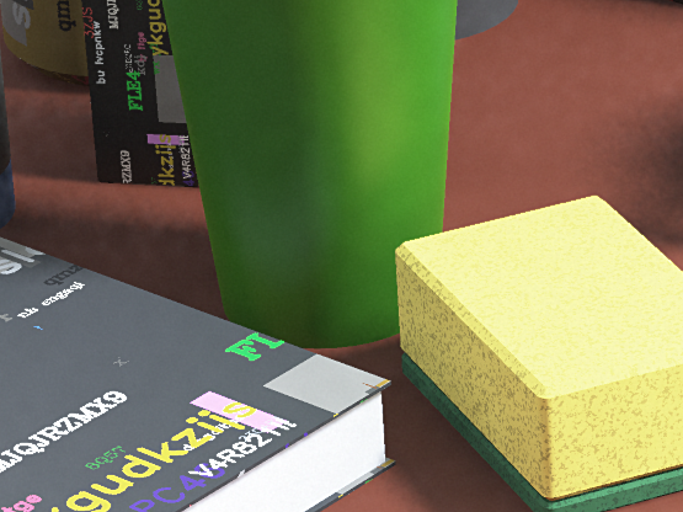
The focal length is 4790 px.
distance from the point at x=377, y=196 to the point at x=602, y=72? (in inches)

6.8

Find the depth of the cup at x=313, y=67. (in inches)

45.5

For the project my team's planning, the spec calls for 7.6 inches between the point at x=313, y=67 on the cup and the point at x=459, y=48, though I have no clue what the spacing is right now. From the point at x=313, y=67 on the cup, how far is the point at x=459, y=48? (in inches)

8

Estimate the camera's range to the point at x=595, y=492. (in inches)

44

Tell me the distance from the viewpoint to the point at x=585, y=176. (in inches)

50.3

